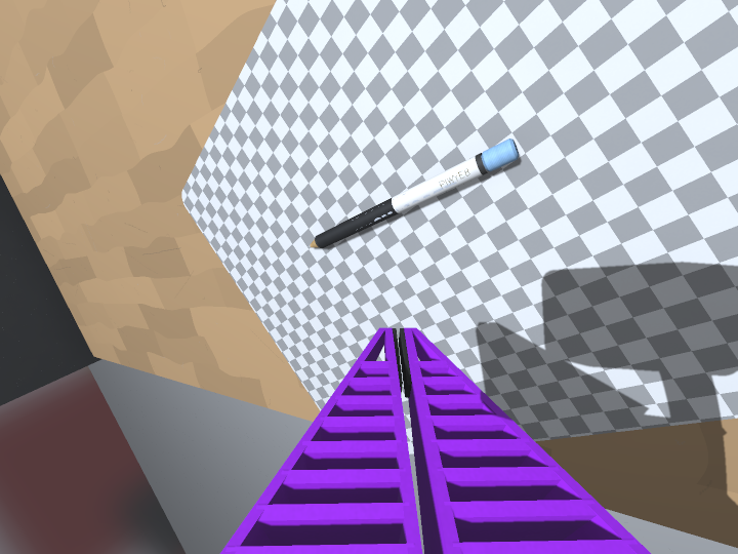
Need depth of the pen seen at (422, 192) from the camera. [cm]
Roughly 14.9 cm from the viewpoint.
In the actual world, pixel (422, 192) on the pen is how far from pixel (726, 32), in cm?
Close to 10.6 cm.
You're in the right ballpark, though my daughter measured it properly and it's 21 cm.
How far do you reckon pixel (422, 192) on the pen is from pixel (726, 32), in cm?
I get 21 cm.
